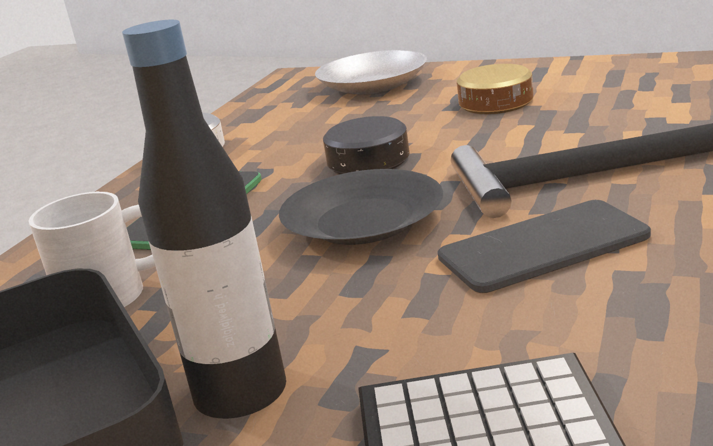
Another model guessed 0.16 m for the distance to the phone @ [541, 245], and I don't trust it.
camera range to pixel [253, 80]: 4.65 m
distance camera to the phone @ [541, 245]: 0.64 m
